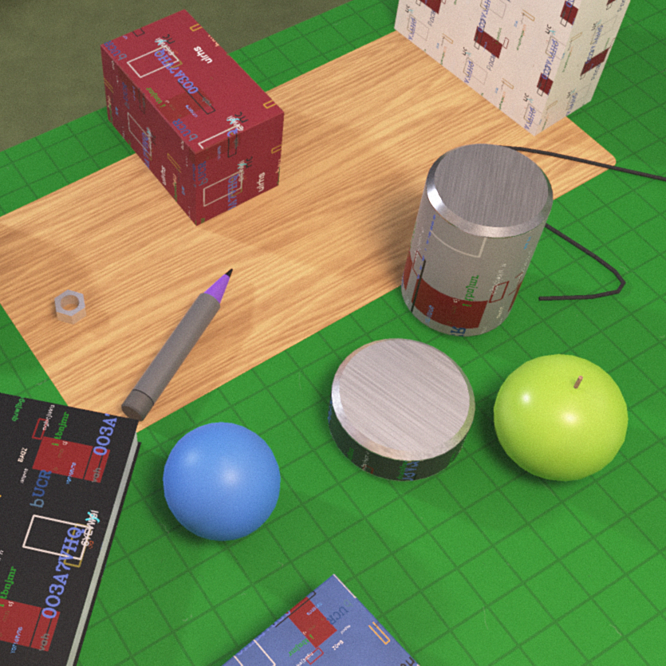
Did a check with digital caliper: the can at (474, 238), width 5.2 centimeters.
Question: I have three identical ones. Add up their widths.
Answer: Going by the figure you gave, it's 15.6 centimeters.

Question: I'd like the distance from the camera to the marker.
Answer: Depth: 50.2 centimeters.

